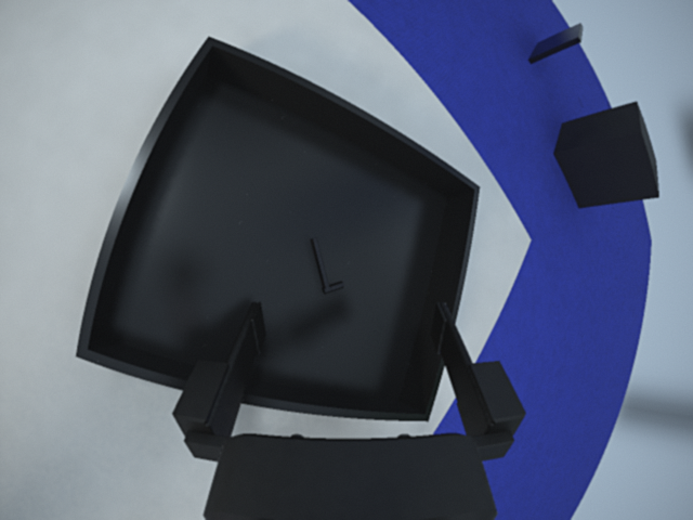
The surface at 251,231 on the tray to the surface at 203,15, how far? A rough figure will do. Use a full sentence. A straight line from the surface at 251,231 on the tray to the surface at 203,15 would be 0.17 meters long.
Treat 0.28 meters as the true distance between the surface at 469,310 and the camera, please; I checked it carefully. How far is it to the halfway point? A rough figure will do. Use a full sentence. Going by the figure you gave, it's 0.14 meters.
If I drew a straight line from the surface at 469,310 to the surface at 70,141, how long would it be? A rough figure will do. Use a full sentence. From the surface at 469,310 to the surface at 70,141 it is 0.34 meters.
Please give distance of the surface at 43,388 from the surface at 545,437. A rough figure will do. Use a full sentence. The straight-line distance between the surface at 43,388 and the surface at 545,437 is 2.34 meters.
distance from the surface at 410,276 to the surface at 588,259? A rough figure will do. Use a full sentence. Measured in 3D, the distance from the surface at 410,276 to the surface at 588,259 is 2.38 meters.
